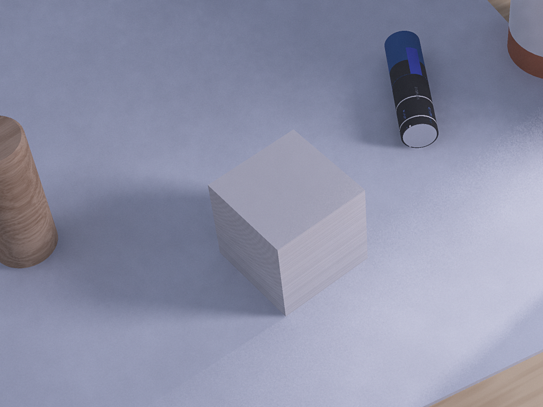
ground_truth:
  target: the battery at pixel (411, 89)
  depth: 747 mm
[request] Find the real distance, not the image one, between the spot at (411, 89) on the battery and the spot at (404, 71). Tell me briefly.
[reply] Straight line: 15 mm.
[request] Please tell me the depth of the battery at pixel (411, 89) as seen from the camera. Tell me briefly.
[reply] According to the information above, 747 mm.
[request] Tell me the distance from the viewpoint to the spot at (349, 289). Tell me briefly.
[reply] The depth is 688 mm.
